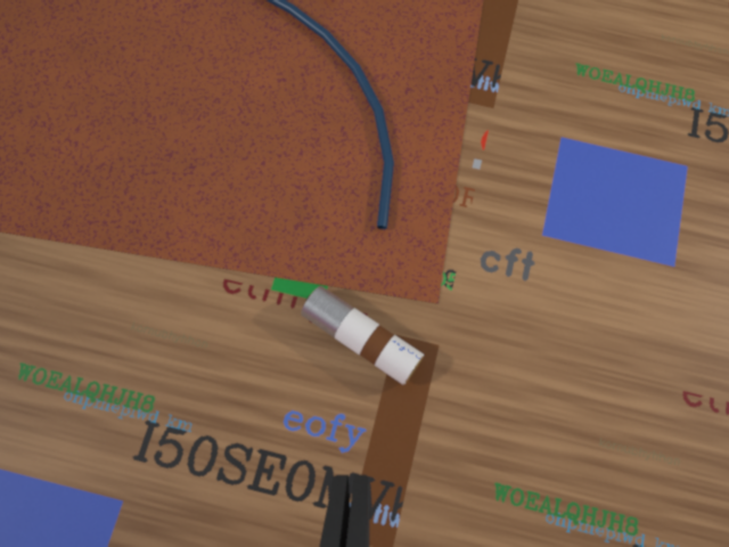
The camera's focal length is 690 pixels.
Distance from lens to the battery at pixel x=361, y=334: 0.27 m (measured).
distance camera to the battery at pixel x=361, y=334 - 0.27 m
